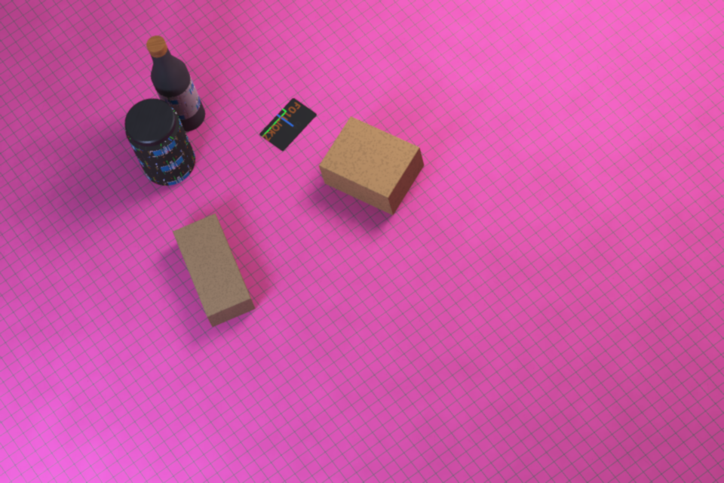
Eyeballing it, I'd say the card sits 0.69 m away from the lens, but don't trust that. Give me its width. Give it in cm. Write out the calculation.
Depth ≈ 359.8 cm
Edge pixels: (277, 114), (298, 134)
Span in the image = √((298 - 277)² + (134 - 114)²) = 29 px
Focal length ≈ 2200 px
True span = depth × span in the image / focal length = 359.8 × 29 / 2200 = 4.7 cm
